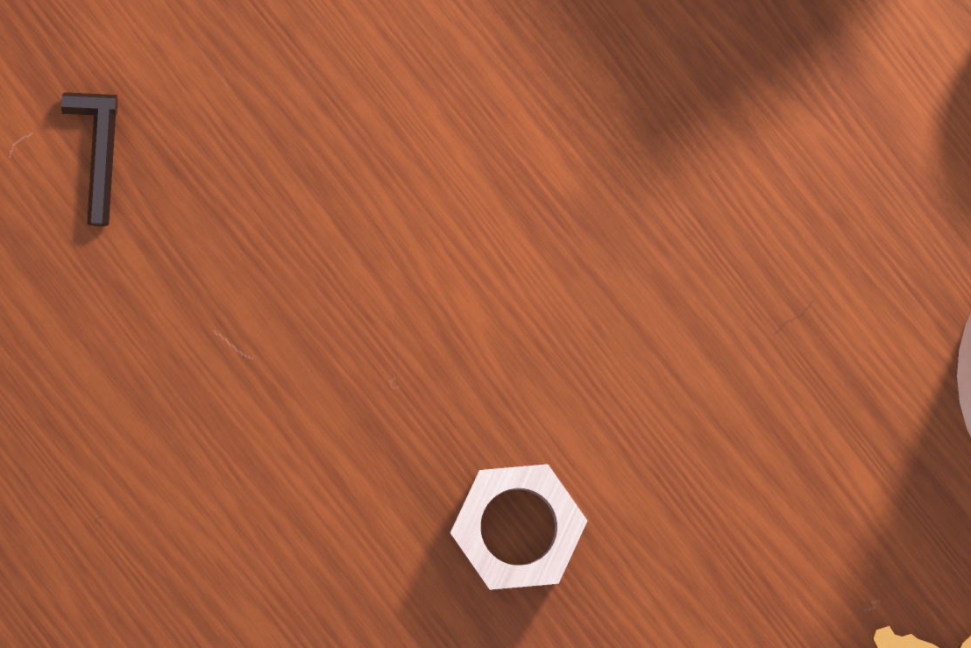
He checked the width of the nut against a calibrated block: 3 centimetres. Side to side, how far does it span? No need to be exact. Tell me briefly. Measured across, the nut comes to 3 centimetres.
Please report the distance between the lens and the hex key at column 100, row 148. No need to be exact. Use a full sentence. The distance from the camera to the hex key at column 100, row 148 is 54 centimetres.
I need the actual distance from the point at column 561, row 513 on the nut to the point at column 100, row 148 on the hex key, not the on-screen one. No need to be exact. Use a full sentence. The distance from the point at column 561, row 513 on the nut to the point at column 100, row 148 on the hex key is 13 centimetres.
